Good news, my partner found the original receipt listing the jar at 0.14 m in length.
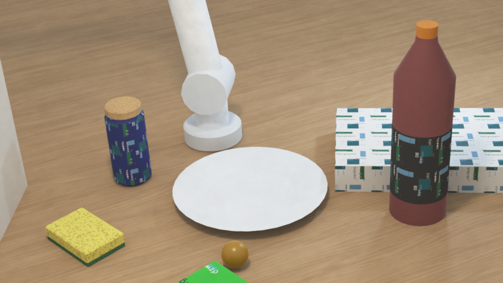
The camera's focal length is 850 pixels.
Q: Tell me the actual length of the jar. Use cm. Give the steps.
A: True size = 14.0 cm (as stated)
There's nothing to calculate: the length is 14.0 cm.
